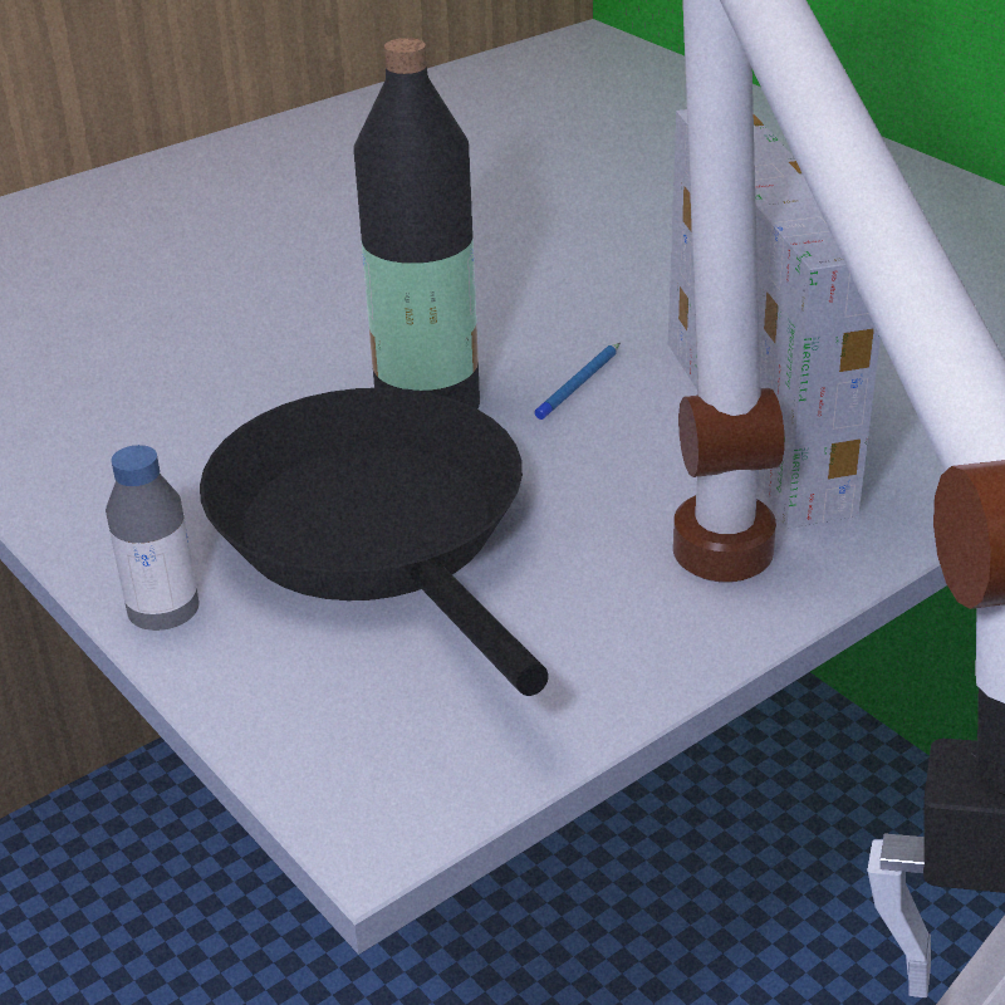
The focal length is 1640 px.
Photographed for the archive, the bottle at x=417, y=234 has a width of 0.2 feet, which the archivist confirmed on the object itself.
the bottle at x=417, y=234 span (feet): 0.7
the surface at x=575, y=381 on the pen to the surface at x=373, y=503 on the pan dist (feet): 0.5
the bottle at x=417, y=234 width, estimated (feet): 0.2
